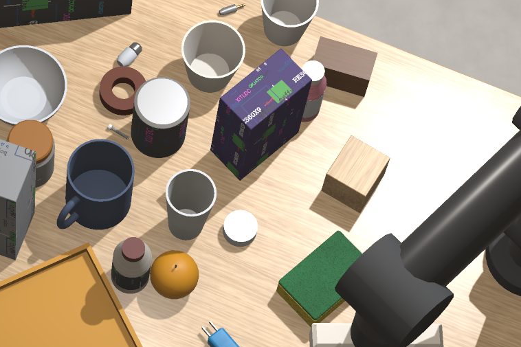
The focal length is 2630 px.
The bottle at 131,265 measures 0.05 m across.
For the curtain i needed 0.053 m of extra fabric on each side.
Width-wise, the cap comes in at 0.05 m.
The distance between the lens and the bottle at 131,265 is 3.39 m.
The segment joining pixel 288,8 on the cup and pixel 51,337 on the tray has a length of 0.58 m.
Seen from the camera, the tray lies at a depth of 3.44 m.
